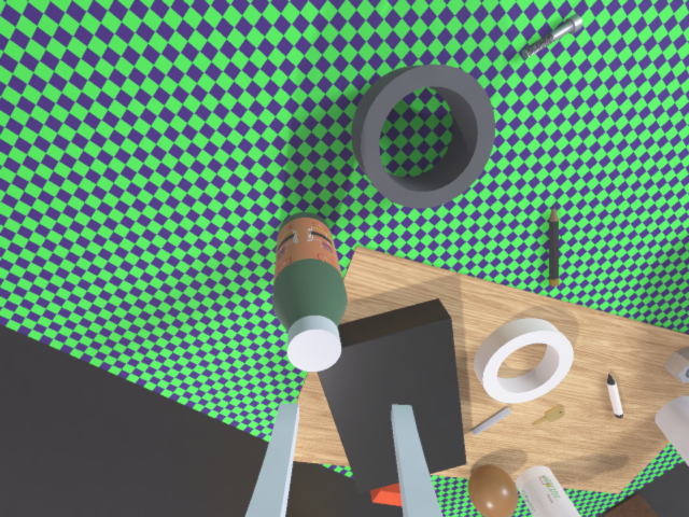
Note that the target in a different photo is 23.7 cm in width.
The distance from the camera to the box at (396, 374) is 38.6 cm.
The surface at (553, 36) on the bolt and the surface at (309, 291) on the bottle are 27.7 cm apart.
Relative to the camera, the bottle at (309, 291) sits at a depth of 22.6 cm.
